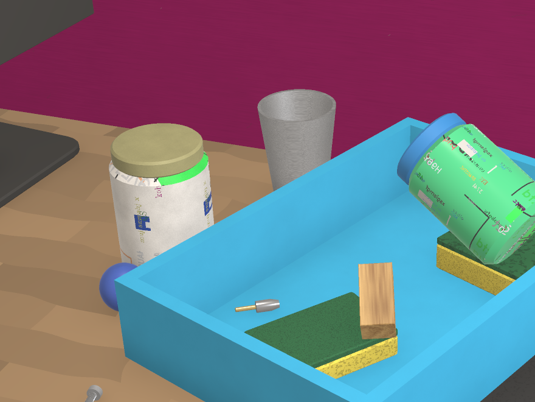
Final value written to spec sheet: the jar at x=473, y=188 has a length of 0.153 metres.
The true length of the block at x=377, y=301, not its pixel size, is 0.071 metres.
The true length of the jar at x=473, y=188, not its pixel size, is 0.153 metres.
